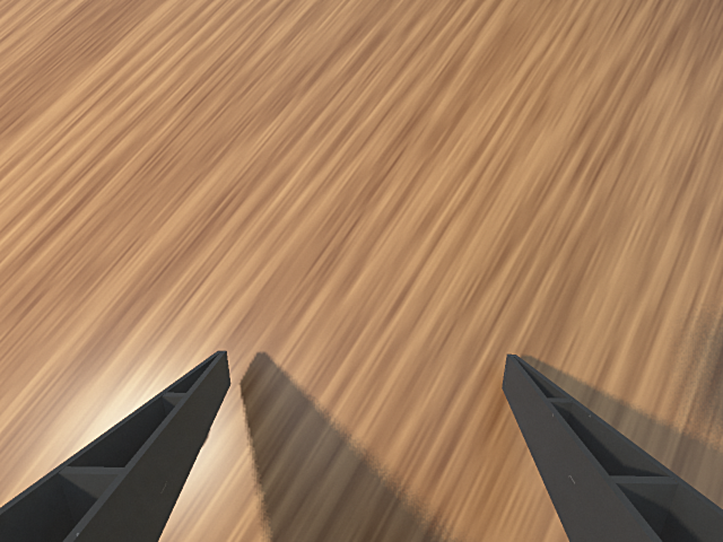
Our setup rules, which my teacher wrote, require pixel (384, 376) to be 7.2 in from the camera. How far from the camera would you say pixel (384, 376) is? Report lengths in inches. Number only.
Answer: 5.6
